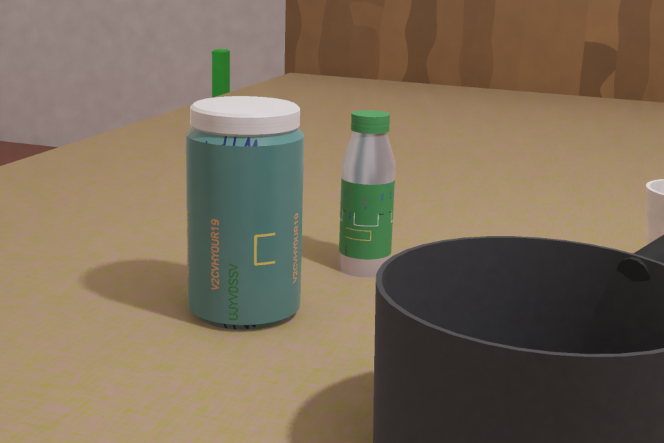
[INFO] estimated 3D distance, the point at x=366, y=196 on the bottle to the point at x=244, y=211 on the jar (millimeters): 148
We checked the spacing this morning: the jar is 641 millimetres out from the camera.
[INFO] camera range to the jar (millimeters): 641
